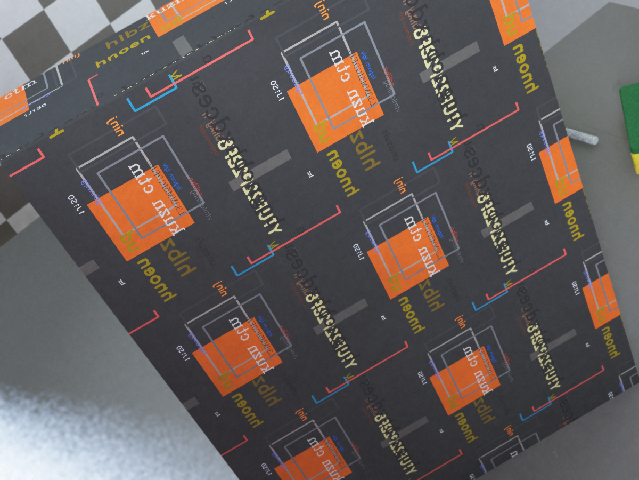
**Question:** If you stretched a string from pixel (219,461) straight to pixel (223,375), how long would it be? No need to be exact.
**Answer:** Between pixel (219,461) and pixel (223,375), the distance is 0.19 meters.

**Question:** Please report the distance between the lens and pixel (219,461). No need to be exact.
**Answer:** In camera coordinates, pixel (219,461) has a depth of 0.59 meters.

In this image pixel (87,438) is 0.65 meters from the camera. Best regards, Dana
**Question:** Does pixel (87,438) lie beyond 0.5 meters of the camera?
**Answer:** Yep.

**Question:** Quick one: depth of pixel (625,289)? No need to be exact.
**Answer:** The depth of pixel (625,289) is 0.56 meters.

